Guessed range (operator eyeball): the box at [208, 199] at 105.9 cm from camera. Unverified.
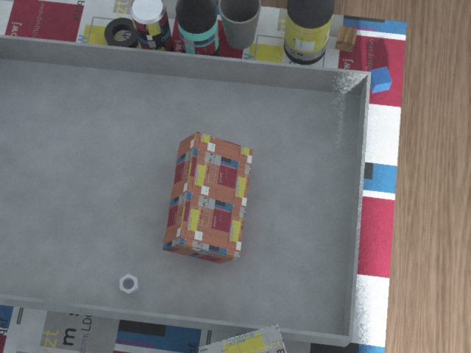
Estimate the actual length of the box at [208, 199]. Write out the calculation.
Distance from the camera ≈ 106.5 cm
Opposite edges: (200, 258), (219, 138)
Size in pixels = √((219 - 200)² + (258 - 138)²) = 121 px
Focal length ≈ 740 px
True size = distance from the camera × size in pixels / focal length = 106.5 × 121 / 740 = 17.4 cm
